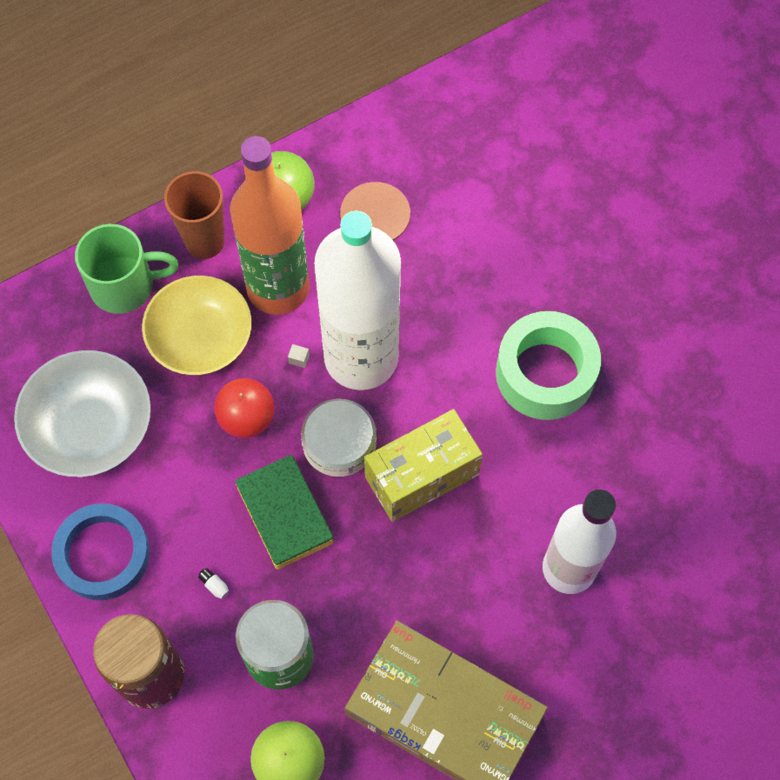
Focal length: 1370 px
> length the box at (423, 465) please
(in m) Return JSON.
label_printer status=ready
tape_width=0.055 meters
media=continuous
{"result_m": 0.12}
